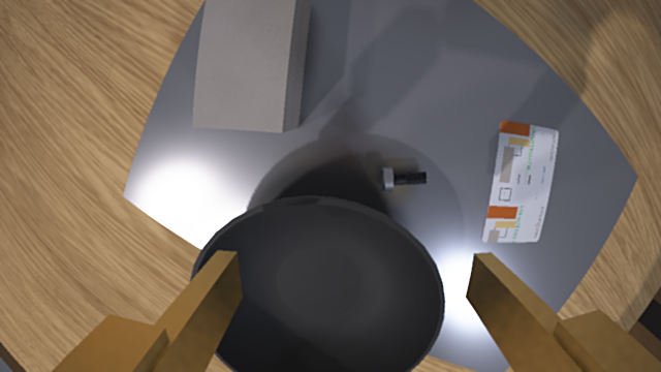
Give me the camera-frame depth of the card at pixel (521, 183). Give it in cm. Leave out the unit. 18.1
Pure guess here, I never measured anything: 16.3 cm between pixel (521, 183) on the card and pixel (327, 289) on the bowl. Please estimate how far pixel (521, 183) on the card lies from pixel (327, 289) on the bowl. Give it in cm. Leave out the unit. 15.5
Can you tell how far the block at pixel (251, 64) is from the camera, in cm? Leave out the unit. 11.9
